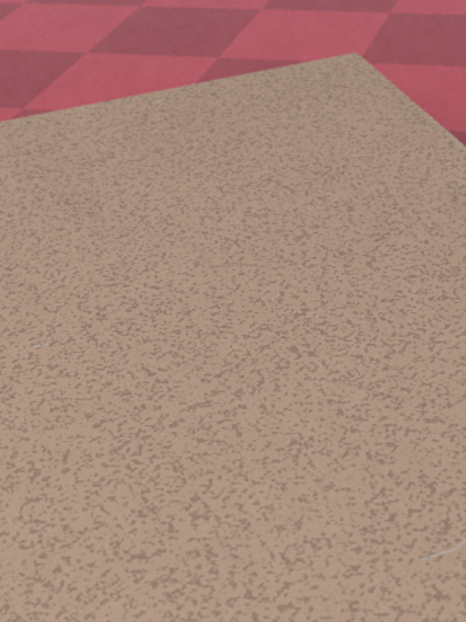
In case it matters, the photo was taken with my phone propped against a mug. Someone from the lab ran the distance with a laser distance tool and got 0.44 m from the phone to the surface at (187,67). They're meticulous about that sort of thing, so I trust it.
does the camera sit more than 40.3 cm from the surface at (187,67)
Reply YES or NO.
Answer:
YES.
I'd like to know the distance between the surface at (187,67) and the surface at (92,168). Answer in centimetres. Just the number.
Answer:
16.3
